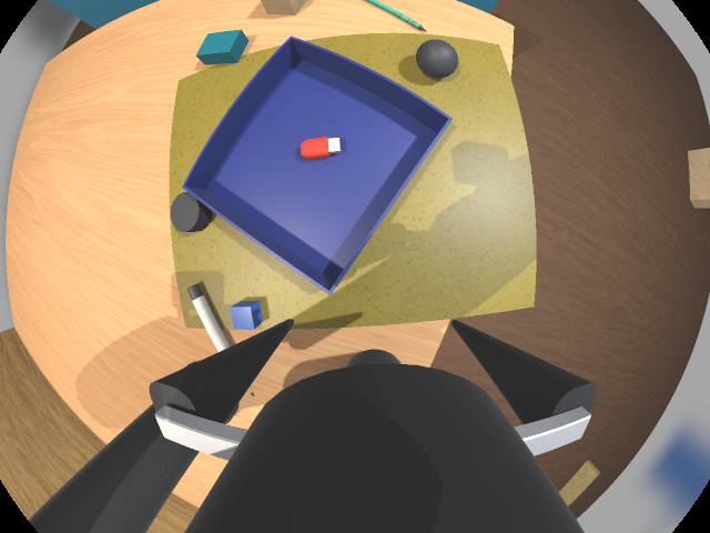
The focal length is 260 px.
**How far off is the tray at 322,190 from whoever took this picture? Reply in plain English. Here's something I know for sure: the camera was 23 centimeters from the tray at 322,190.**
23 centimeters from the camera.

